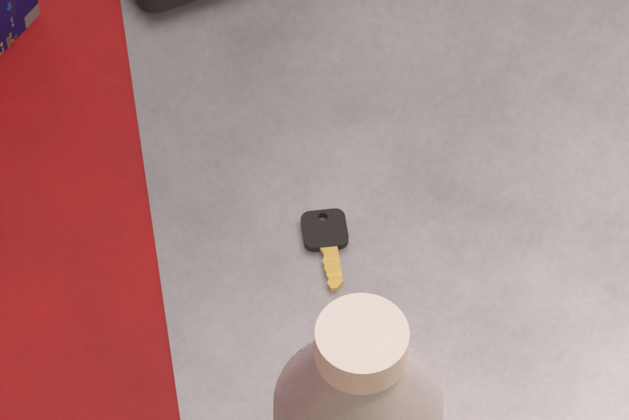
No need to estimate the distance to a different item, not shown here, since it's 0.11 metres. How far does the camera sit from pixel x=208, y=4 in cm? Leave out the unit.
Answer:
93.2
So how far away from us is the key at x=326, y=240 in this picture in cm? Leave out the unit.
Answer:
85.6
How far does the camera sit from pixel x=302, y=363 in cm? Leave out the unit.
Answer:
69.1
